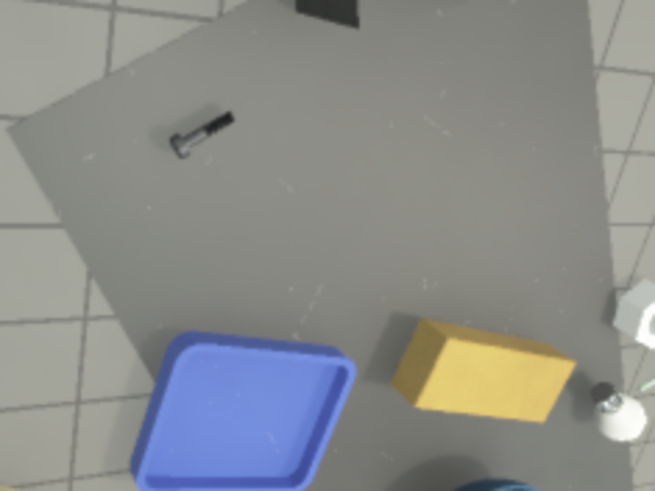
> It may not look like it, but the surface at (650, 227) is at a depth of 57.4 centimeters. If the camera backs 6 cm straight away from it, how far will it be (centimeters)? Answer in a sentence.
Going by the figure you gave, it's 63.4 cm.
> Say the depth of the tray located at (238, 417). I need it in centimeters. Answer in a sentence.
The depth is 44.2 cm.
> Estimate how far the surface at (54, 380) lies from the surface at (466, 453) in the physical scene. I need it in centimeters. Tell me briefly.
Straight line: 32.3 cm.
